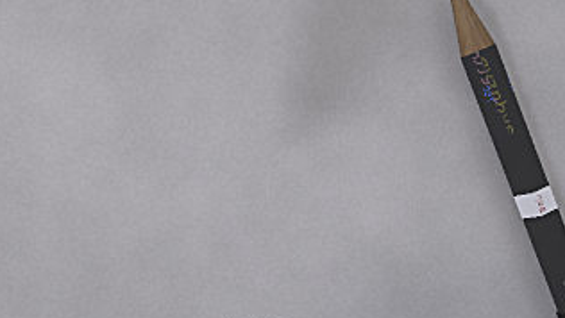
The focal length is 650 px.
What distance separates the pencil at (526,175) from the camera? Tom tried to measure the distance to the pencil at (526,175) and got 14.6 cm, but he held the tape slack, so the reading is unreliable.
approx. 15.9 cm

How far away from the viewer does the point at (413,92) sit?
approx. 16.4 cm

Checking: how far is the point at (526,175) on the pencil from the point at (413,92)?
approx. 3.4 cm

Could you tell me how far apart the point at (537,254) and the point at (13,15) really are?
approx. 13.8 cm

